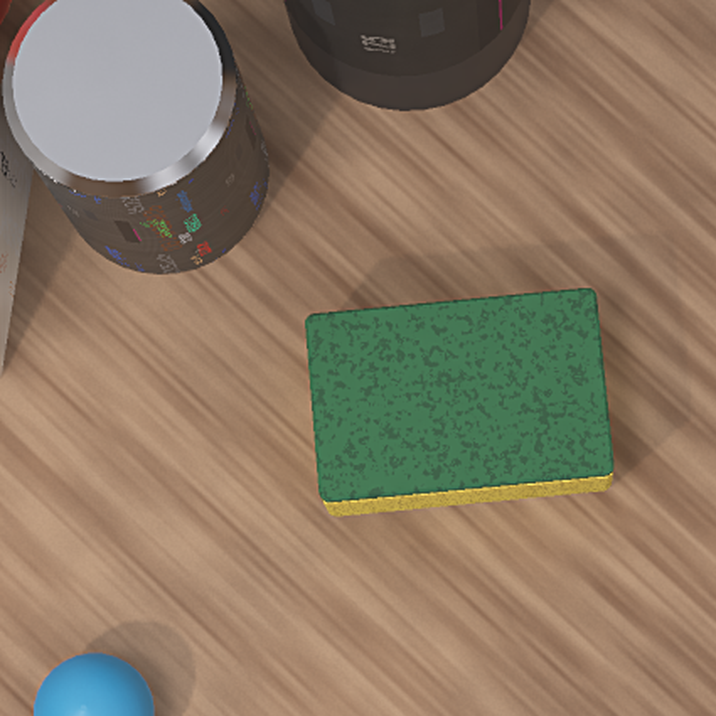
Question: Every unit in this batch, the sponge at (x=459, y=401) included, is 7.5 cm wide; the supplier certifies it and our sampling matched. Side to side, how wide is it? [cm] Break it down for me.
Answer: Physical size ≈ 7.5 cm (given)
Answer: 7.5 cm
